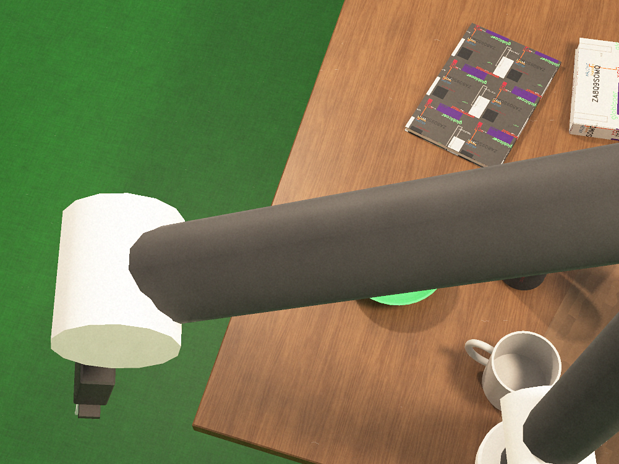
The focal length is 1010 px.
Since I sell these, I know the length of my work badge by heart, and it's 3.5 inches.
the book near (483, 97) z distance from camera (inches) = 62.2
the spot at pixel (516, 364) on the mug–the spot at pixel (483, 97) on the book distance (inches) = 17.1
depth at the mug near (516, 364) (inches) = 54.9
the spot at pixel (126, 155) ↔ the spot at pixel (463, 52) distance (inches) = 39
